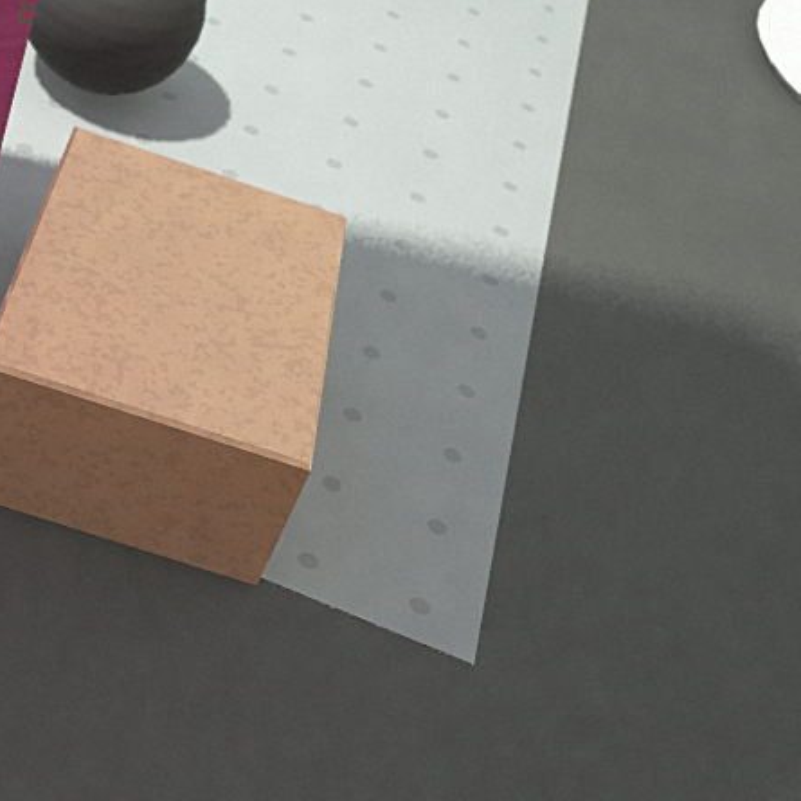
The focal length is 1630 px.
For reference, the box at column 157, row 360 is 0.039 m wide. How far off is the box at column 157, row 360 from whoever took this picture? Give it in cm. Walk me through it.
Physical size = 3.9 cm, as given
Edge pixels: (1, 304), (319, 410)
Size in pixels = √((319 − 1)² + (410 − 304)²) = 335 px
Distance = focal length × physical size / size in pixels = 1630 × 3.9 / 335 = 19.0 cm
